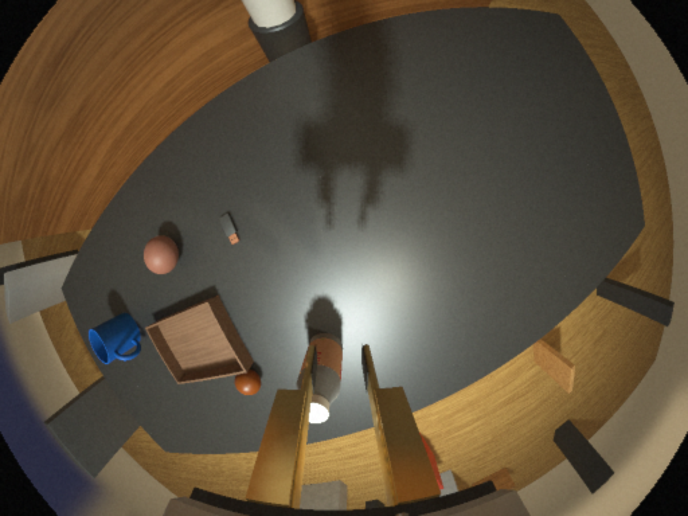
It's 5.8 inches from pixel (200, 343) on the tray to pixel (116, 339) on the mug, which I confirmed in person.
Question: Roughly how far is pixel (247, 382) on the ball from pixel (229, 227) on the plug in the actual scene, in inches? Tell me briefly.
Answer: Straight line: 7.1 inches.

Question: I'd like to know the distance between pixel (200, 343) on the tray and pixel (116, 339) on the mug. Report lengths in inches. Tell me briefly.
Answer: 5.8 inches

